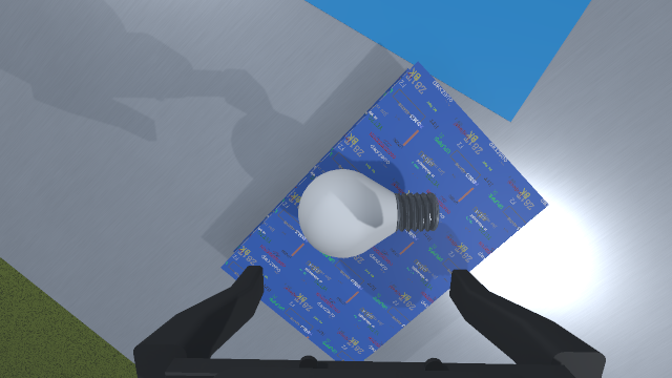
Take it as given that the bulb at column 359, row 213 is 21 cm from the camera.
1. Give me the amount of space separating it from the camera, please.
21 cm
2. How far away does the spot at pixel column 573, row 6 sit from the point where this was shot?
approximately 27.3 cm
